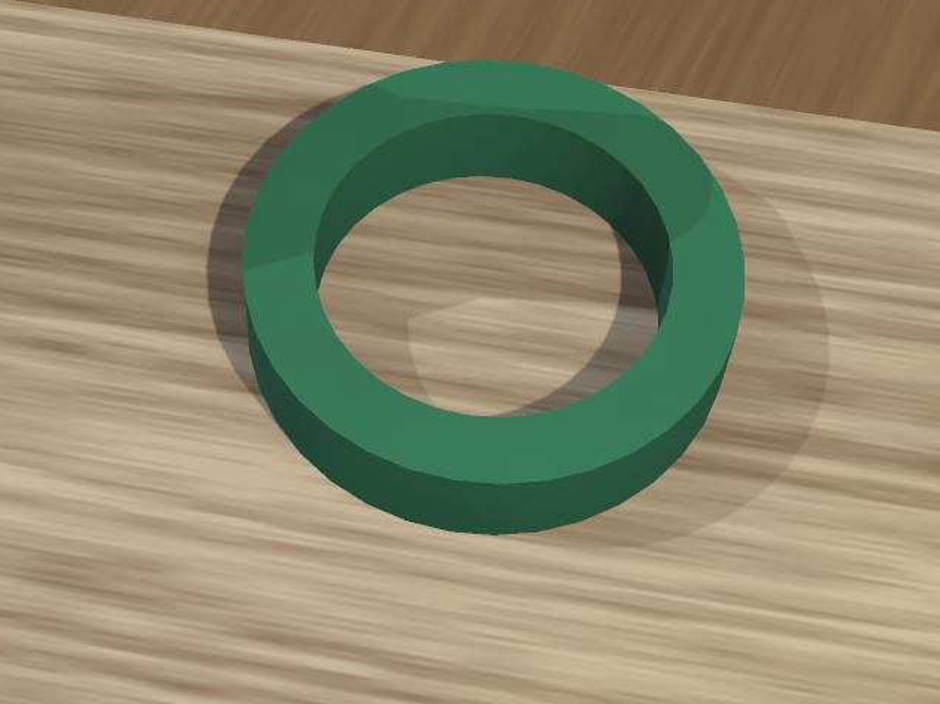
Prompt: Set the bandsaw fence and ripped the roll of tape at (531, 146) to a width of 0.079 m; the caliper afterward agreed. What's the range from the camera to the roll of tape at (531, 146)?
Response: 0.358 m

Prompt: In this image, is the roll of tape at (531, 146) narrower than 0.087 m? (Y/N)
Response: Y

